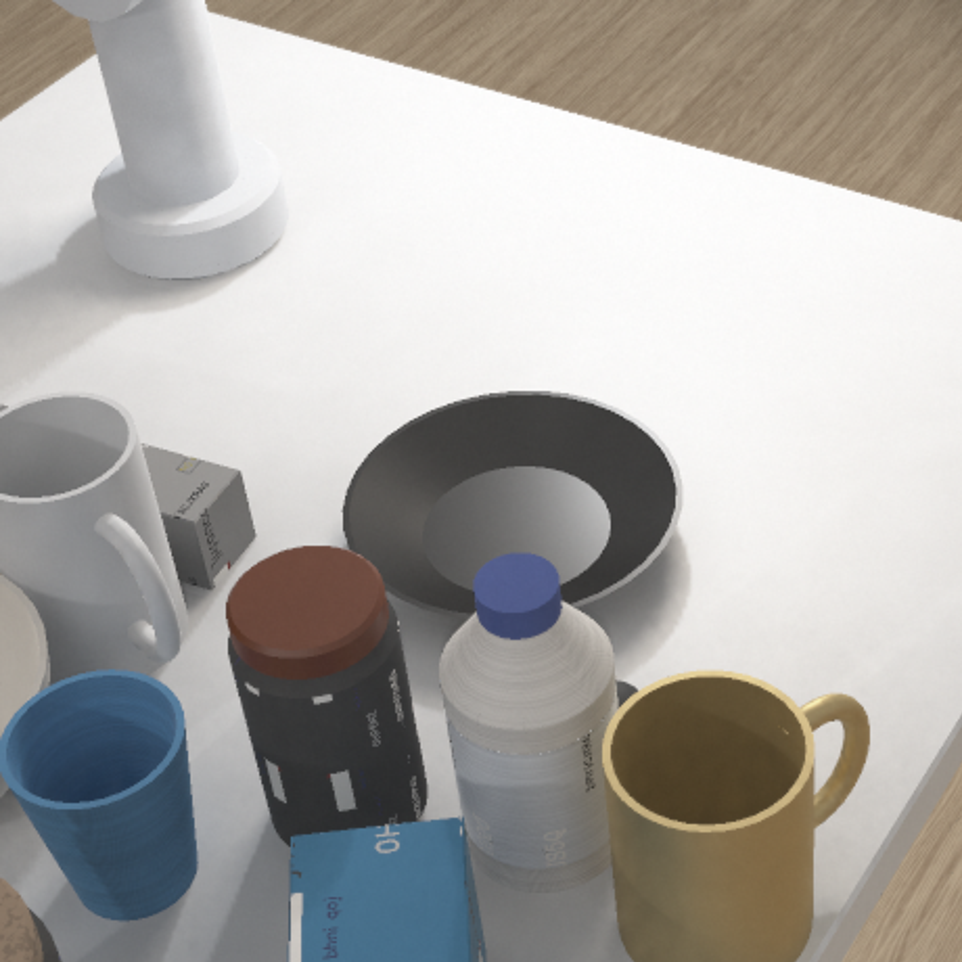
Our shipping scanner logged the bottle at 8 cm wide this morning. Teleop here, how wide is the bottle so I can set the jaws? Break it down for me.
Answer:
True size ≈ 8.0 cm (given)
So the width is 8.0 cm.
